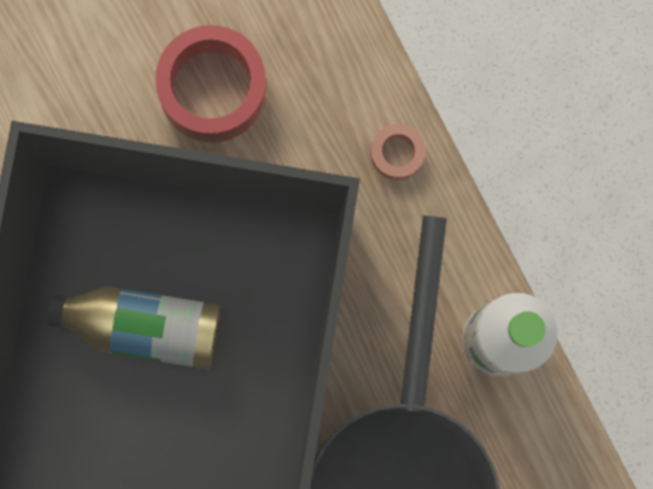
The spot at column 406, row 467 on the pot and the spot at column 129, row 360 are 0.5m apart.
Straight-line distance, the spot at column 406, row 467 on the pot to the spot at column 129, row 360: 0.5m.
